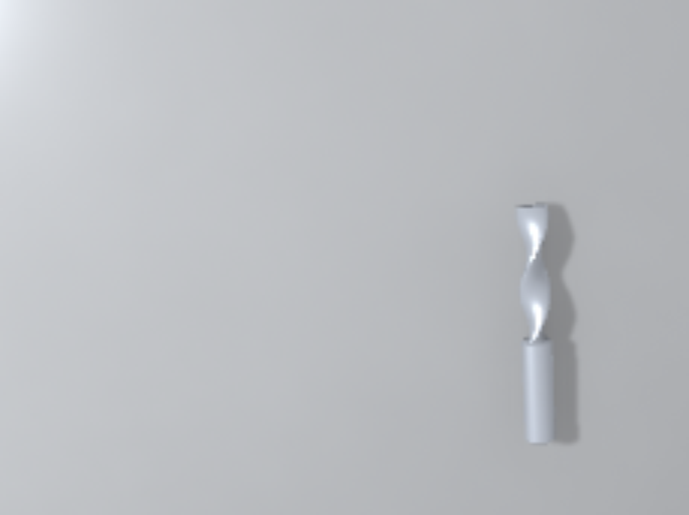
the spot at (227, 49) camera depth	15 in
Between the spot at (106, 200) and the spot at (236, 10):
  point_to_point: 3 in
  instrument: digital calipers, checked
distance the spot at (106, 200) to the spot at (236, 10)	3 in
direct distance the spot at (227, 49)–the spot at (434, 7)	3 in
